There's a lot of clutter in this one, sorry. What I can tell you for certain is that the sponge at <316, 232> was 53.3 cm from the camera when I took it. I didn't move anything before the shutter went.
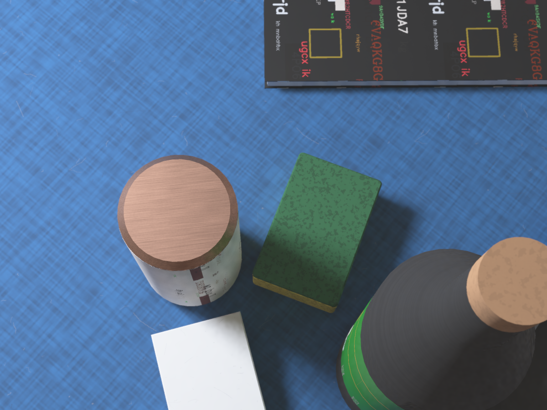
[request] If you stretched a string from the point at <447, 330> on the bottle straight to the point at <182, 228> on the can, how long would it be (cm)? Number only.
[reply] 16.4
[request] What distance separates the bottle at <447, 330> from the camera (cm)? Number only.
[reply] 32.6
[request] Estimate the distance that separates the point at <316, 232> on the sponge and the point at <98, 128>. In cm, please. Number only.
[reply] 15.7
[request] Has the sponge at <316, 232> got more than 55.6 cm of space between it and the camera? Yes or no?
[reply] No.
